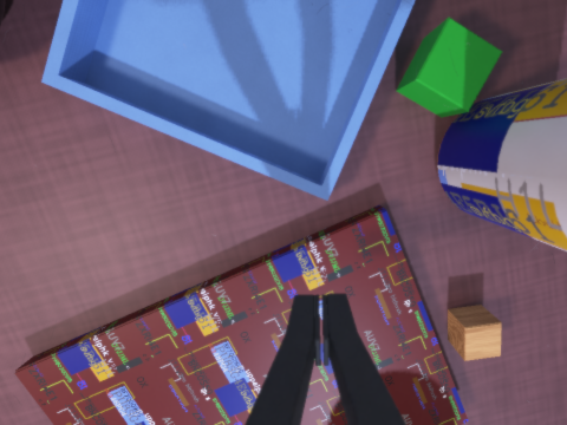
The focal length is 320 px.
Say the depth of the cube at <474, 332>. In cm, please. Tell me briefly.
Depth: 16.6 cm.
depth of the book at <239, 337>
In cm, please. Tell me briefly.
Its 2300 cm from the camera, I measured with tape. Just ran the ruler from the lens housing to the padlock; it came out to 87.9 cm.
About 18.1 cm, going by the photo. Is 2300 cm a typo?
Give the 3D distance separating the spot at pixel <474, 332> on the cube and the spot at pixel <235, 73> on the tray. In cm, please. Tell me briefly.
Around 18.8 cm.
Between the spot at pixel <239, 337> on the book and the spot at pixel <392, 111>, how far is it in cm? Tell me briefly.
roughly 14.9 cm
